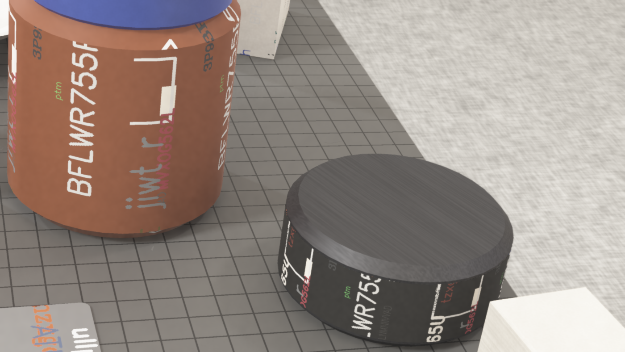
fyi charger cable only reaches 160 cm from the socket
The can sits 43 cm from the camera.
